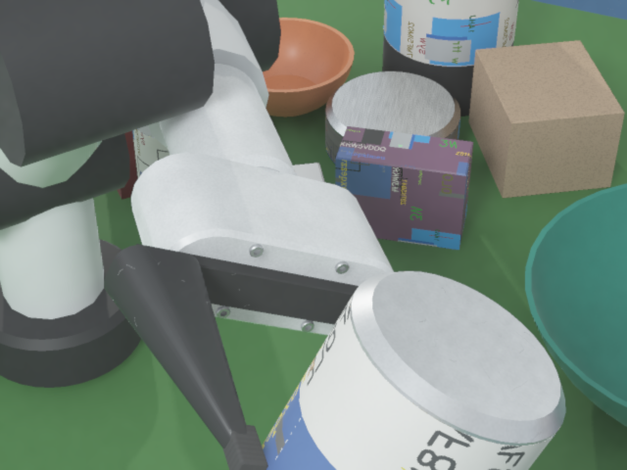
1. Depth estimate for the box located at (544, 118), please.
about 736 mm
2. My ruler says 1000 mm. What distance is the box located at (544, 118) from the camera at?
1000 mm
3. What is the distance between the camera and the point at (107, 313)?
about 873 mm
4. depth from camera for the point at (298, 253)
about 579 mm
